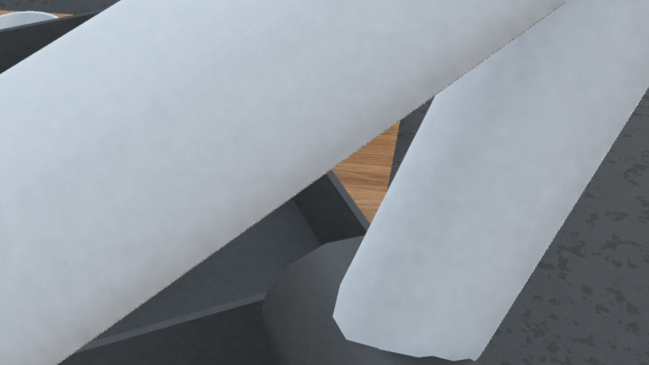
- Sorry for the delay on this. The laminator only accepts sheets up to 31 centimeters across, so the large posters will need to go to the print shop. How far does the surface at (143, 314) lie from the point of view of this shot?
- 64.1 centimeters
